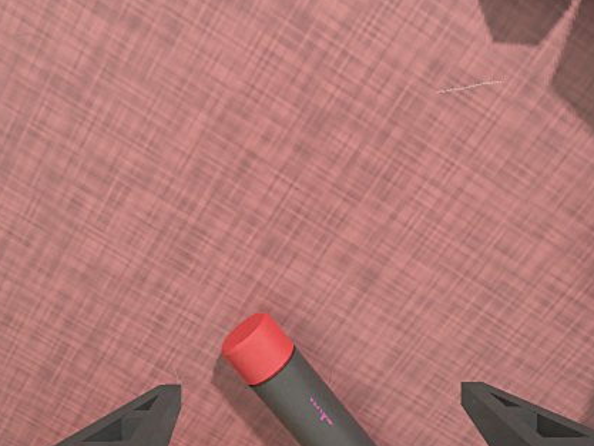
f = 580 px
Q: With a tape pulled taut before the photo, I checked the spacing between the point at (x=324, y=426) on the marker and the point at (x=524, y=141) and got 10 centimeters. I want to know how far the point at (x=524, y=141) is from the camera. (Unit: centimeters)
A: ~16.3 centimeters
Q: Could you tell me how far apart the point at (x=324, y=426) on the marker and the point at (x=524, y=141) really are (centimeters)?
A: 10 centimeters
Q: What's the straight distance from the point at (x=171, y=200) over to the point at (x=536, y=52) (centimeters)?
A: ~11 centimeters
